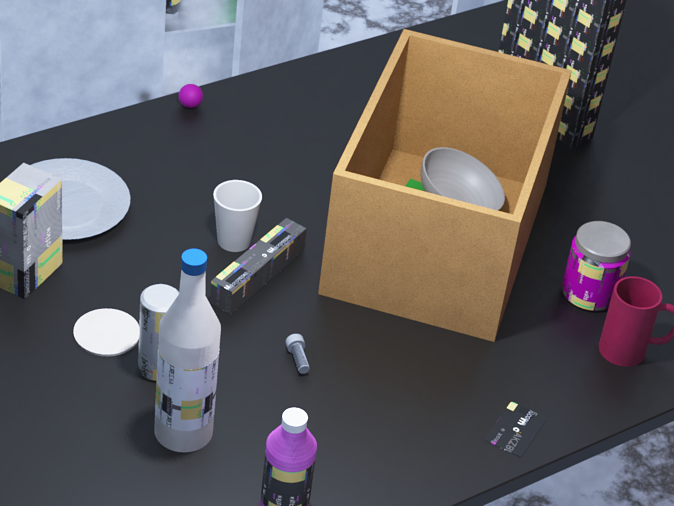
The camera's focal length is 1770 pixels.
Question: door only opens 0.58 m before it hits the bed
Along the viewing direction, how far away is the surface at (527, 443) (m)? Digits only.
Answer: 2.34

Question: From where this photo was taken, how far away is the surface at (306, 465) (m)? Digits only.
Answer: 2.14

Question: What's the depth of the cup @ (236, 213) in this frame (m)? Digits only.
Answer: 2.52

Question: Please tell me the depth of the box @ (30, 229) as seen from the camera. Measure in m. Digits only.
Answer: 2.39

